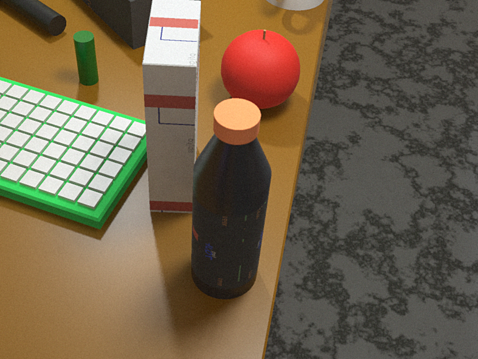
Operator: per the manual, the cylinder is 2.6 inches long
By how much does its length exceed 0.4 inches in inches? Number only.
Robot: 2.2
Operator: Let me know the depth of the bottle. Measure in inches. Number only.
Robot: 19.8
